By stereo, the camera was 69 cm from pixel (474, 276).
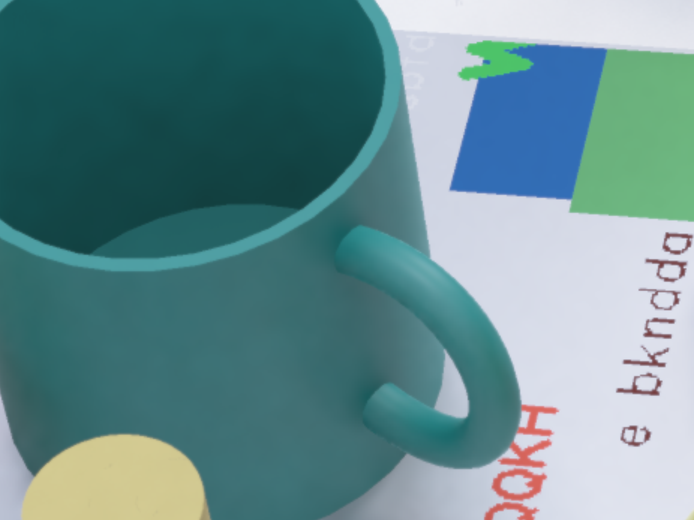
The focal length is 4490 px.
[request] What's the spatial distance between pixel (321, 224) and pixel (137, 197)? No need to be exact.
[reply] 8 cm
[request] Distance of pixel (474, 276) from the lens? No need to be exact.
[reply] 69 cm
